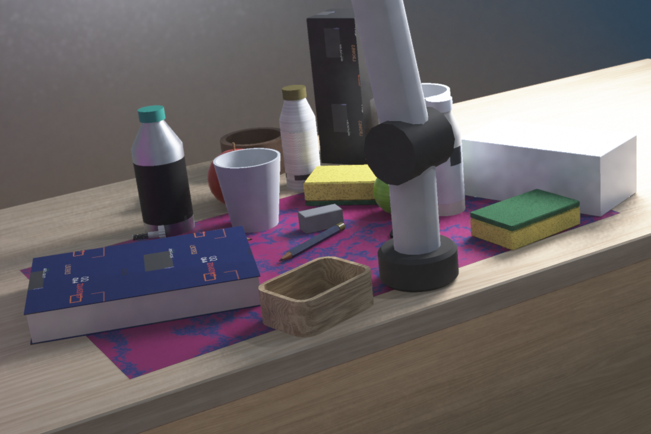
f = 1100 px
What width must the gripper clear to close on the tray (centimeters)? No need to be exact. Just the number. 11
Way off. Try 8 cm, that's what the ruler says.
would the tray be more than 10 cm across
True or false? false
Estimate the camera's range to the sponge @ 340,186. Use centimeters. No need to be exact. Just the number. 96
